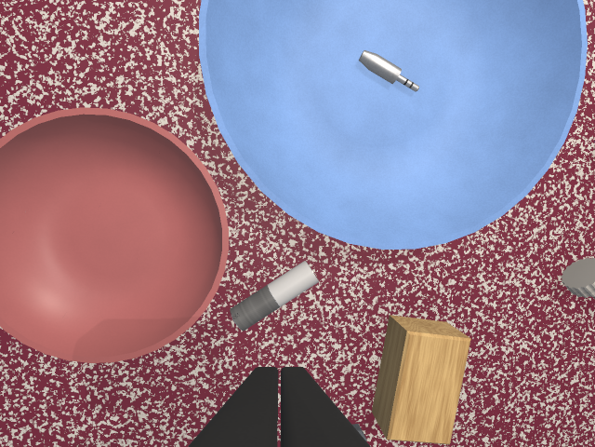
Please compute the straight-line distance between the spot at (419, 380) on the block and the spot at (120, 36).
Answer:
9.5in or so.
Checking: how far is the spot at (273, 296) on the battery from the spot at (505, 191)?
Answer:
Just about 5.2in.
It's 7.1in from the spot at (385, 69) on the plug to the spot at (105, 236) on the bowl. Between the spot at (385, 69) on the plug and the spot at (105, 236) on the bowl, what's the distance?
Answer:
I get 7.1in.
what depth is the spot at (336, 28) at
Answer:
The camera is 8in from the spot at (336, 28).
